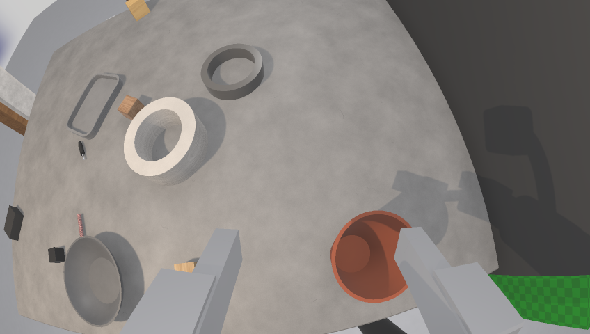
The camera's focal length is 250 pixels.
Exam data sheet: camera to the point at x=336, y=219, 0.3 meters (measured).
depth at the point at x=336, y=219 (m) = 0.3
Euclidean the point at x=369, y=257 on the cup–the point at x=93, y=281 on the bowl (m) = 0.407
